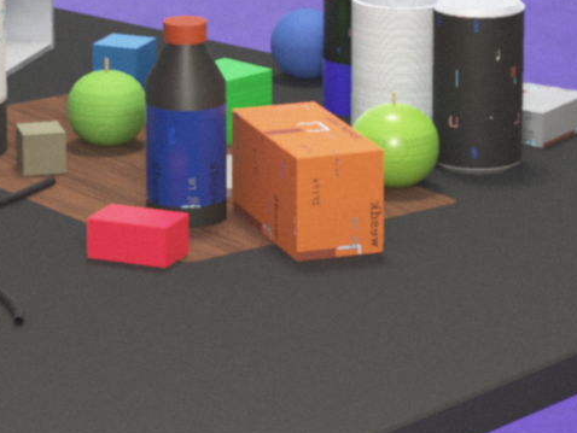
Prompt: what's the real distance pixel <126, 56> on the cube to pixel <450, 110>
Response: approx. 1.1 feet

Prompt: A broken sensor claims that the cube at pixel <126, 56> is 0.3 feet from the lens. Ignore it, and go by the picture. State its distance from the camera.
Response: approx. 9.1 feet

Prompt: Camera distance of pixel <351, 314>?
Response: approx. 7.4 feet

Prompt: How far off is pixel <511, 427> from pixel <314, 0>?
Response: approx. 8 feet

